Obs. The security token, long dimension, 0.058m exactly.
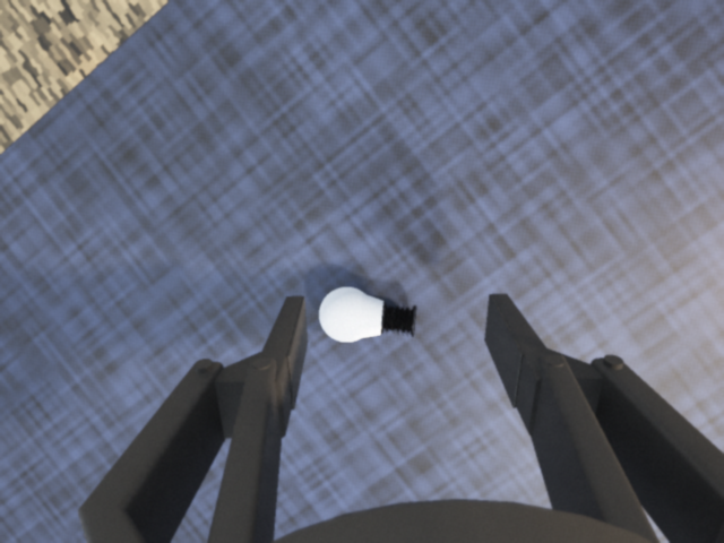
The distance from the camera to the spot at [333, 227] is 0.209m.
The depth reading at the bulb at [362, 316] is 0.191m.
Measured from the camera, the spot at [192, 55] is 0.207m away.
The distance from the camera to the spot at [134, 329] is 0.222m.
